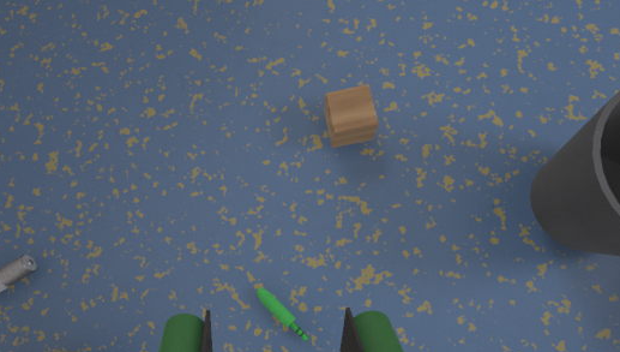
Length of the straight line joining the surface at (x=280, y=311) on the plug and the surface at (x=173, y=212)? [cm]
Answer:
around 10.2 centimeters
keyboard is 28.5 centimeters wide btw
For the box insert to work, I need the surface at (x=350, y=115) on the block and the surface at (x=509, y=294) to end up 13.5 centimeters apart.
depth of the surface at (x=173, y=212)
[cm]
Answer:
around 26.7 centimeters
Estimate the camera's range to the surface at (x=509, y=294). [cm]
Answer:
around 25.2 centimeters
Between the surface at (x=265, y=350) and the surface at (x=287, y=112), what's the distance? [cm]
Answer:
around 16.4 centimeters
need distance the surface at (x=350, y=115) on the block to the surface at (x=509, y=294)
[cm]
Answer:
around 14.5 centimeters
